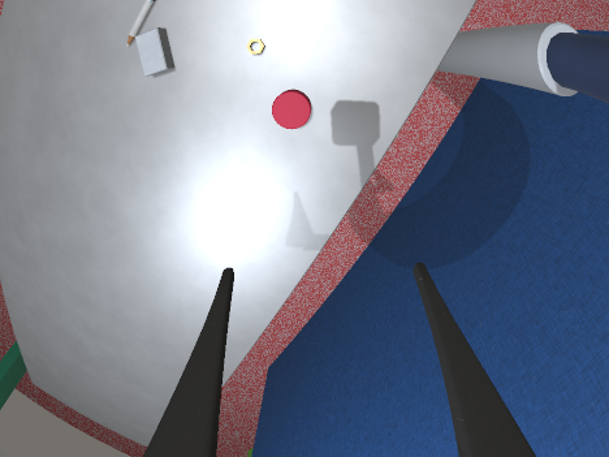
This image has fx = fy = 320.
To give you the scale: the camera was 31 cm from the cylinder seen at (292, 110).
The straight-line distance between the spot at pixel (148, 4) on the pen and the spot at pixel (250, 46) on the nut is 13 cm.
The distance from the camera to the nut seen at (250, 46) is 29 cm.
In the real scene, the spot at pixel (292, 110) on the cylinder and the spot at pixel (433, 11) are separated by 19 cm, point to point.
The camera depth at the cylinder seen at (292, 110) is 31 cm.
